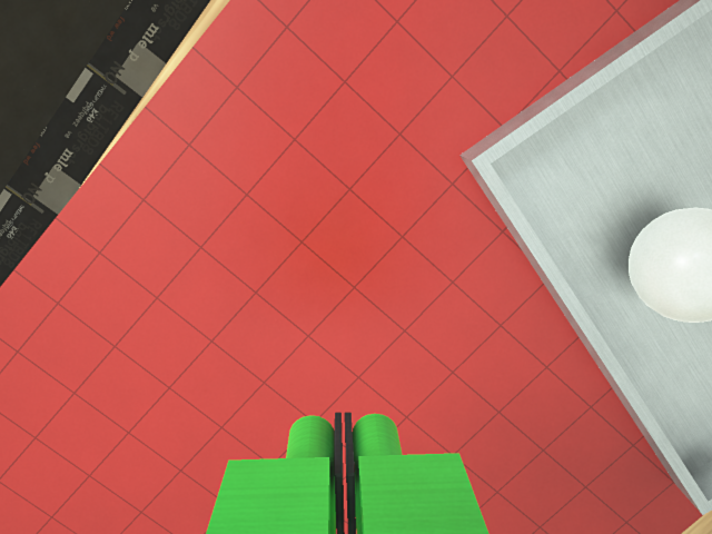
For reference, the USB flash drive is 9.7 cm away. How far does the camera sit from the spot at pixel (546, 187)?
22.8 cm
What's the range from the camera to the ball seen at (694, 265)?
19.9 cm
